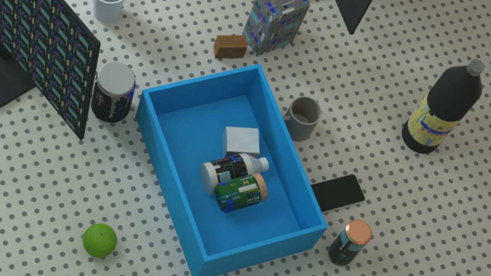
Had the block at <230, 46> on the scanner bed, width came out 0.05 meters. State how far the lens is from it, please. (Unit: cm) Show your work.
Physical size = 5.0 cm (from the question)
Opposite edges: (230, 35), (230, 58)
Size in pixels = 58 - 35 = 23 px
Focal length ≈ 1070 px
Depth = focal length * physical size / size in pixels = 1070 * 5.0 / 23 = 232.6 cm
